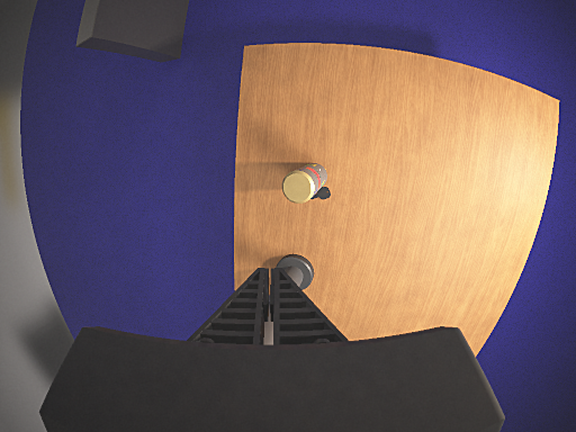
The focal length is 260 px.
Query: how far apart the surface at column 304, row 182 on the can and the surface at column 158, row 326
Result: The direct distance between the surface at column 304, row 182 on the can and the surface at column 158, row 326 works out to 221cm.
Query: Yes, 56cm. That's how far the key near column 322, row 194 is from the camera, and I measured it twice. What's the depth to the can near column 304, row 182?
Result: The can near column 304, row 182 sits 41.9cm from the camera.
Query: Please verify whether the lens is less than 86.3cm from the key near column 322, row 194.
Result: Yes.
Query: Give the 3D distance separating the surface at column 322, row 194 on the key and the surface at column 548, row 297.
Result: The straight-line distance between the surface at column 322, row 194 on the key and the surface at column 548, row 297 is 170.7cm.
